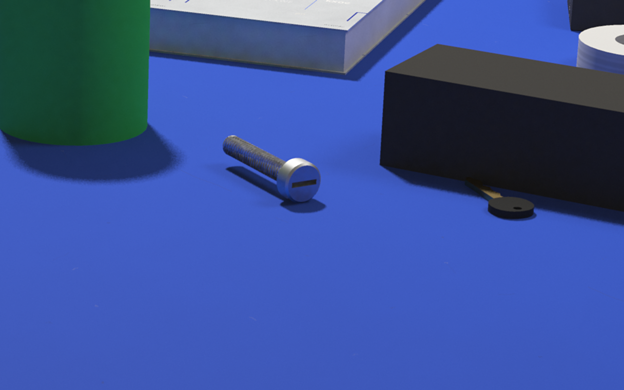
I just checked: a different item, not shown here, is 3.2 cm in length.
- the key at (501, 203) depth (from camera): 103.7 cm
